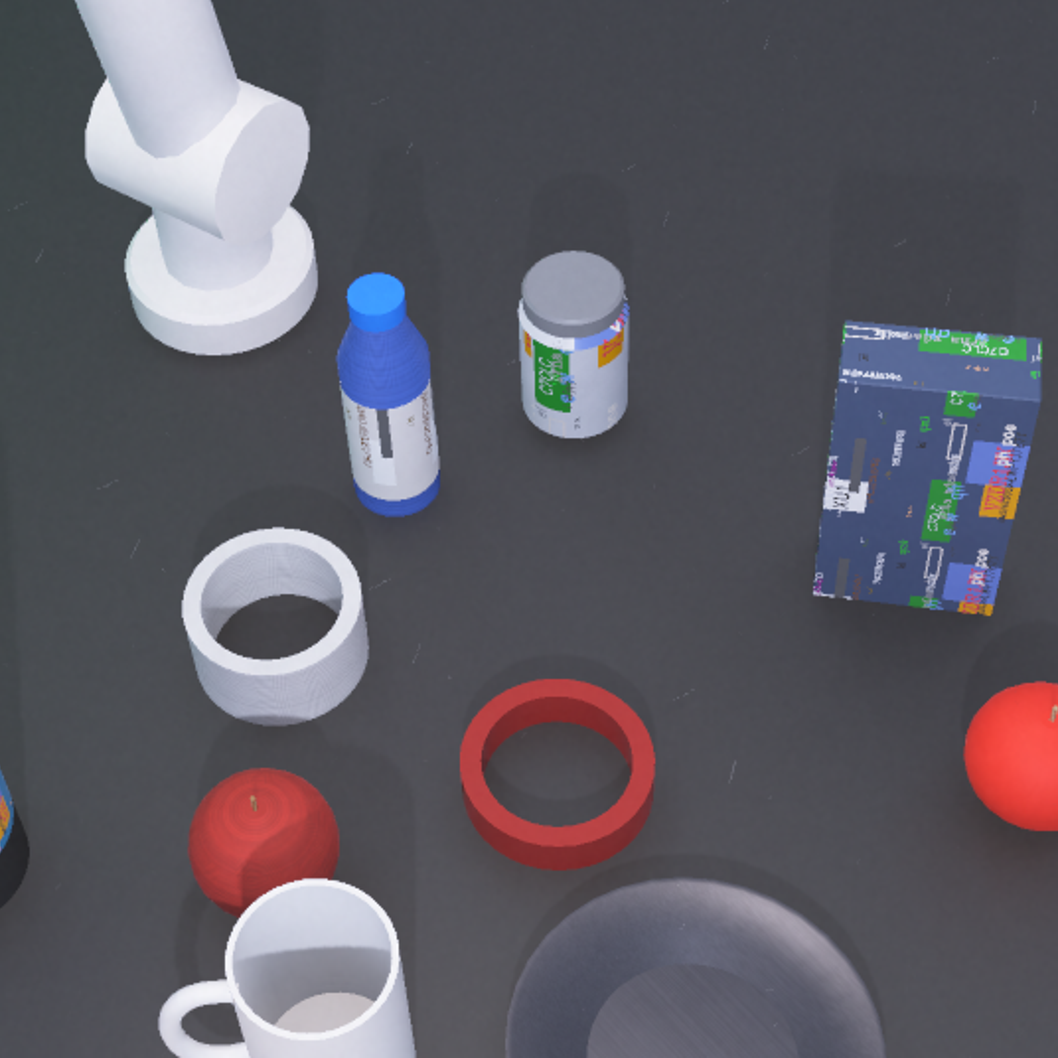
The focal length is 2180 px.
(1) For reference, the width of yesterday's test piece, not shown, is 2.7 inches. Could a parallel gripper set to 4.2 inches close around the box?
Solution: Yes.
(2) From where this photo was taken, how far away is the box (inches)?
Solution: 42.3
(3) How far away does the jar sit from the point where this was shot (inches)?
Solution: 47.1
